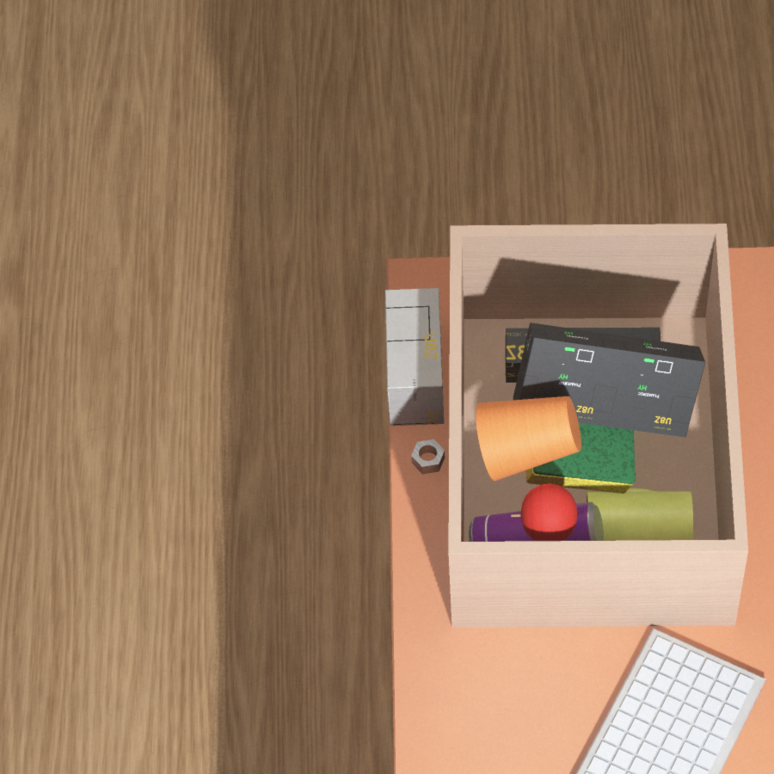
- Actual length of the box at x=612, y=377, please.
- 0.19 m
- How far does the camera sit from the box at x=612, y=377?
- 2.57 m
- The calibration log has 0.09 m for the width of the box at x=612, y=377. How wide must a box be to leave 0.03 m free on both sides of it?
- 0.15 m
